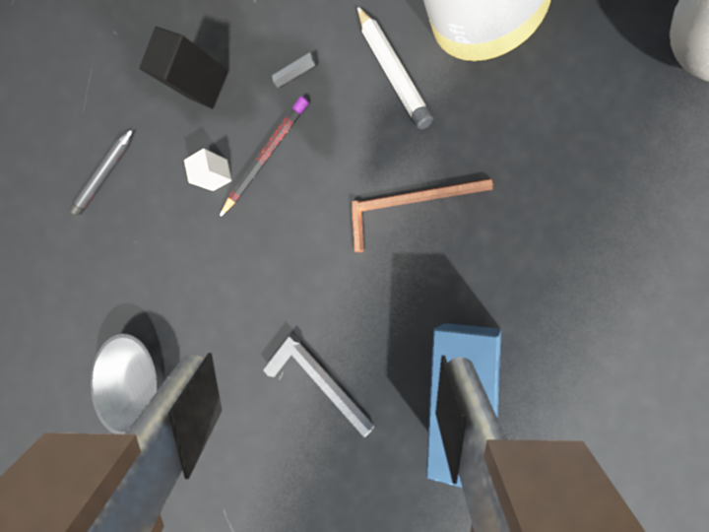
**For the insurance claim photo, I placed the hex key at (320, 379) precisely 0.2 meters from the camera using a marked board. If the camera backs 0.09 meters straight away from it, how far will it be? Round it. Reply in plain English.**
Going by the figure you gave, it's 0.29 meters.

